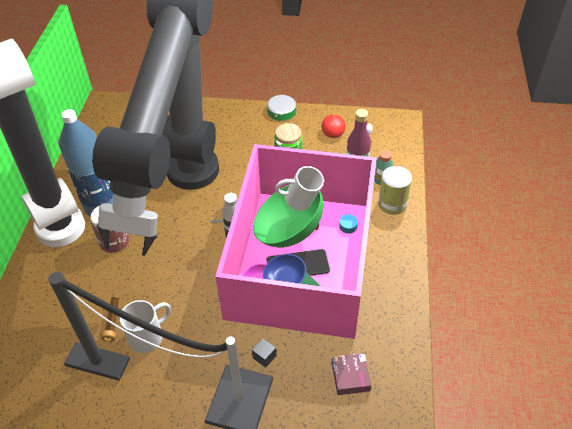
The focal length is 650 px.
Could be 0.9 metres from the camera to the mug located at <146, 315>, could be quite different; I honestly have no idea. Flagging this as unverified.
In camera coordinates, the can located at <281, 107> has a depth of 1.9 metres.
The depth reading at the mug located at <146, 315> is 1.4 metres.
